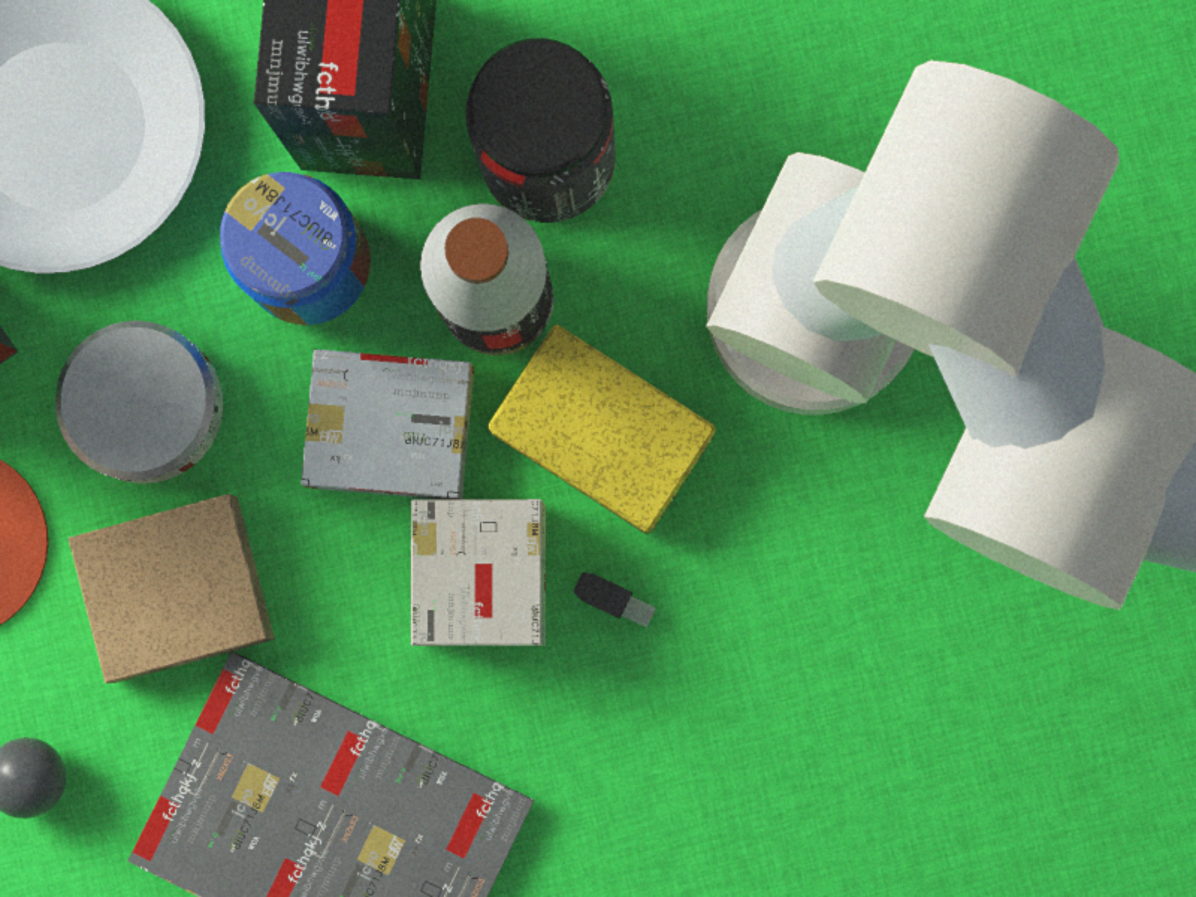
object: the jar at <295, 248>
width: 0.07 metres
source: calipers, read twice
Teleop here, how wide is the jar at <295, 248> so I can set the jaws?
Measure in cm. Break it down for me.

Real size: about 7.0 cm (from the question)
There's nothing to calculate: the width is 7.0 cm.
